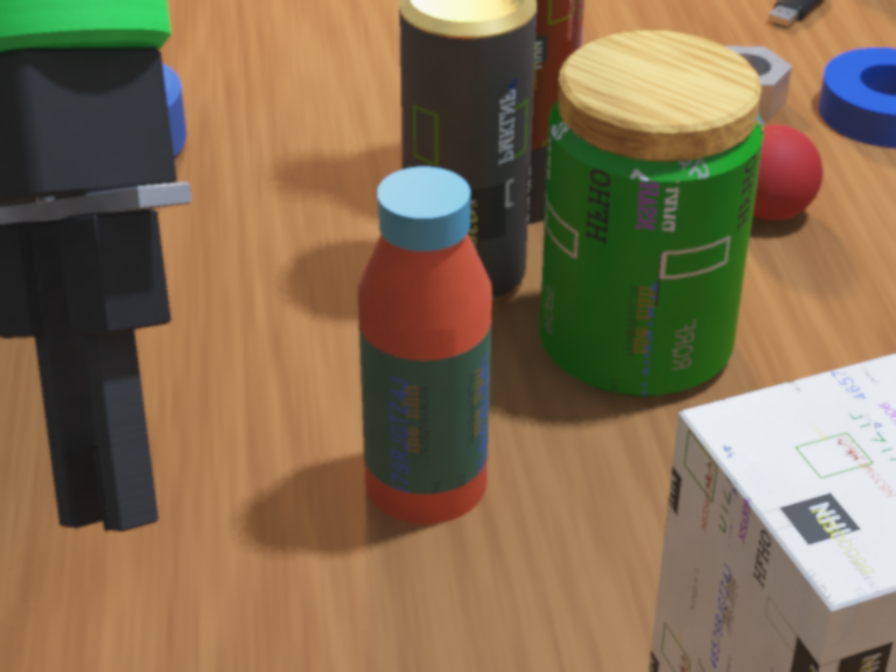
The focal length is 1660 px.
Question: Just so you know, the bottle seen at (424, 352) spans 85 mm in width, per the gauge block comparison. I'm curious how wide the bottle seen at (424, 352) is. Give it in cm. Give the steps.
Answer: Actual size = 8.5 cm, as given
No estimate is needed, so the answer is 8.5 cm.
